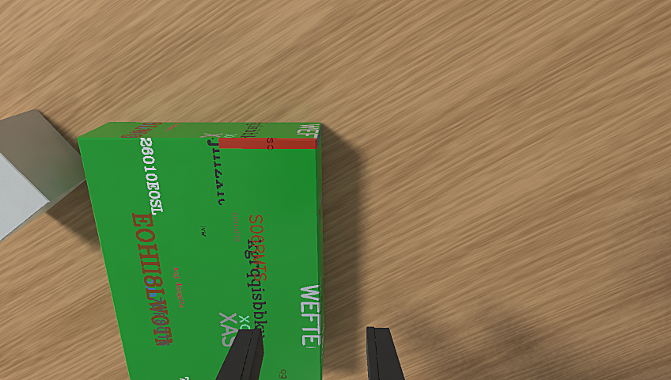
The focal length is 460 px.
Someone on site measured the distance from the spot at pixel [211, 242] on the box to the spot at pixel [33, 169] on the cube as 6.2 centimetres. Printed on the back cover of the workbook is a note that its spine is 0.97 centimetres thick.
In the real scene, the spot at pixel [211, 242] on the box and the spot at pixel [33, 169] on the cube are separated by 6.2 centimetres, point to point.
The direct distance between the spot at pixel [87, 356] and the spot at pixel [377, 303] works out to 13.5 centimetres.
